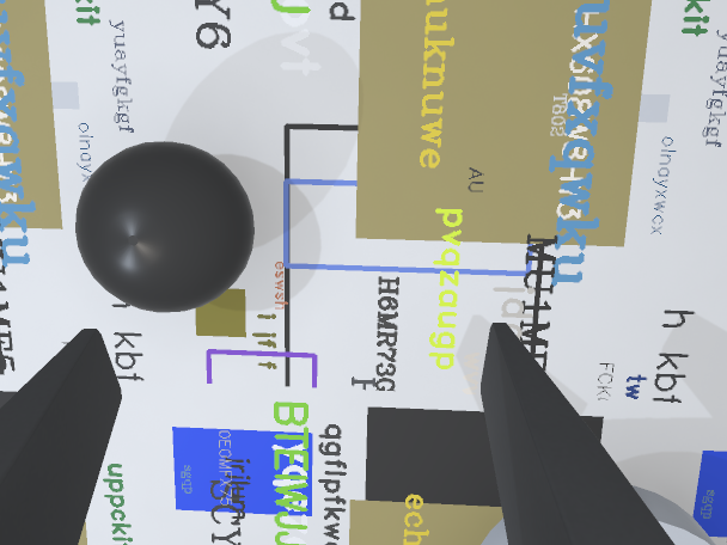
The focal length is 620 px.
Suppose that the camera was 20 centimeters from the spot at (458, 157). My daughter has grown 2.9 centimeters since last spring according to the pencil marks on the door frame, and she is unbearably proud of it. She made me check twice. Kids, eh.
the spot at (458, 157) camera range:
20 centimeters.
